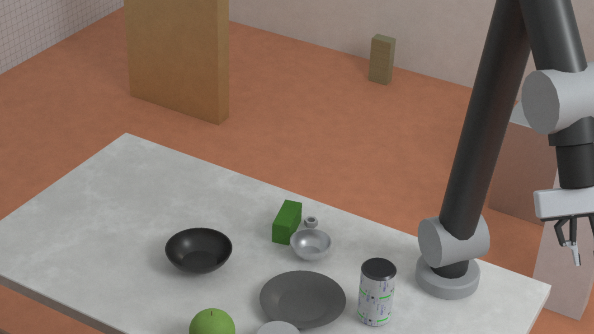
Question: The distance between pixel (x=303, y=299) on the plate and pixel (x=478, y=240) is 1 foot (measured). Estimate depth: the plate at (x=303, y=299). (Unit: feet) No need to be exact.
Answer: 5 feet

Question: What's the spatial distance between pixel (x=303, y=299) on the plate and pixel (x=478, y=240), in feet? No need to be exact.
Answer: 1 foot

